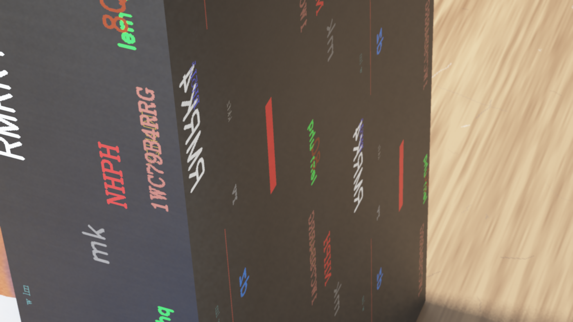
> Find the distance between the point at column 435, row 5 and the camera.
~0.813 m.
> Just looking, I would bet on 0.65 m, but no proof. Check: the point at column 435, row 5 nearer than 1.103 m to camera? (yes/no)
Yes.
